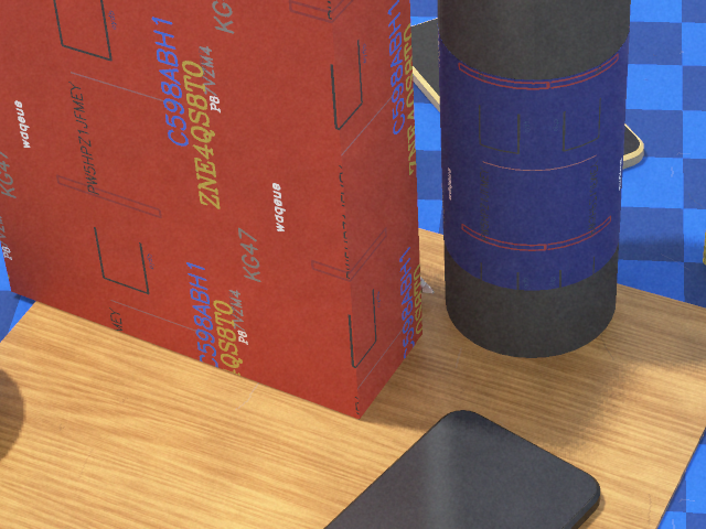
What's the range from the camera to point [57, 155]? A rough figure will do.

around 33 in

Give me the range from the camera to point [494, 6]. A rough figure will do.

around 30 in

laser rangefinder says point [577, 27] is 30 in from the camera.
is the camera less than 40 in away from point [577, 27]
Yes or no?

yes

